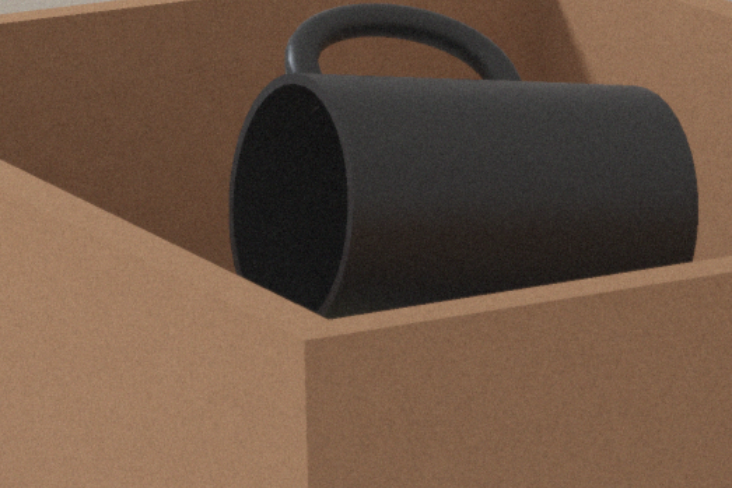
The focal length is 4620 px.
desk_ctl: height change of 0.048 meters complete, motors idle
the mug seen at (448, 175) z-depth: 1.27 meters
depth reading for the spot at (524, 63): 1.57 meters
